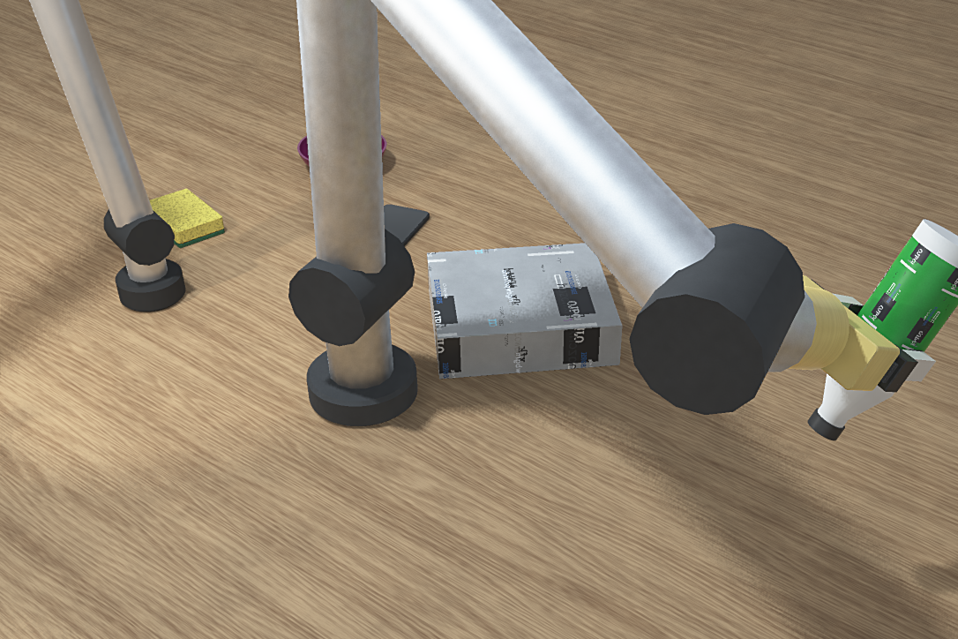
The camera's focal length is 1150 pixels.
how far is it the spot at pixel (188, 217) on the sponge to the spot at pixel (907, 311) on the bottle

approx. 100.6 centimetres

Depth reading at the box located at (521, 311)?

approx. 133 centimetres

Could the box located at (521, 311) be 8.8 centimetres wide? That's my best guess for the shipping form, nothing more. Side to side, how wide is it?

approx. 21.2 centimetres

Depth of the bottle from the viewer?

approx. 93.5 centimetres

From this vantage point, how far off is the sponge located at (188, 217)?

approx. 154.7 centimetres

